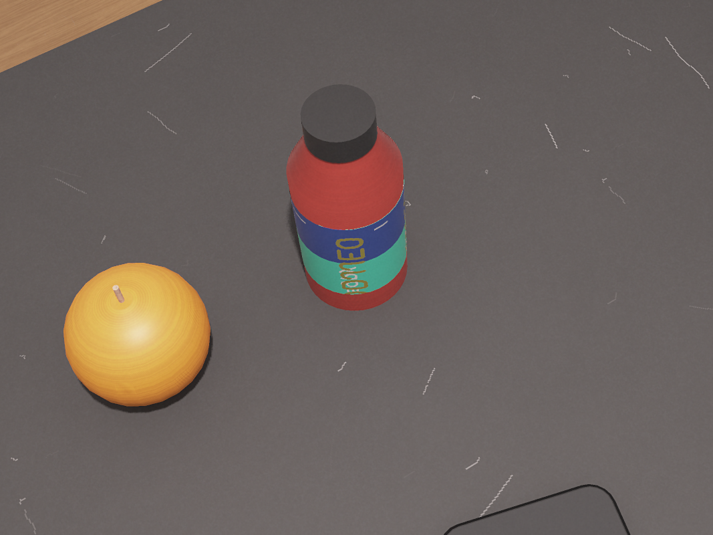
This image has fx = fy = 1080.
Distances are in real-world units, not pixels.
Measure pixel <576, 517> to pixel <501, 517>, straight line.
1.2 in.
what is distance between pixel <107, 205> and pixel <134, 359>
5.2 in.
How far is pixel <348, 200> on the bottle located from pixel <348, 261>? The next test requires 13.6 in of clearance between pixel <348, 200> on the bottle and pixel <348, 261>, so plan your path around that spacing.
1.6 in.
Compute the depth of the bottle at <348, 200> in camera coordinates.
17.3 in.
